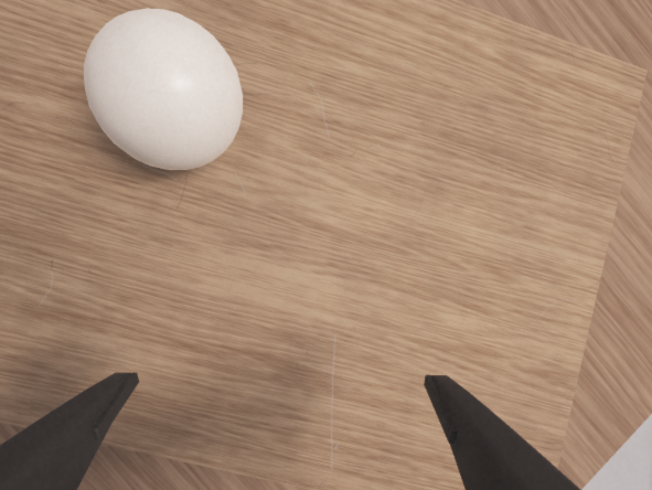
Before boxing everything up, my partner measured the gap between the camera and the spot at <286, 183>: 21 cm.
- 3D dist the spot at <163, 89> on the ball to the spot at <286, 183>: 9.1 cm
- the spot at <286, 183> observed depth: 21 cm
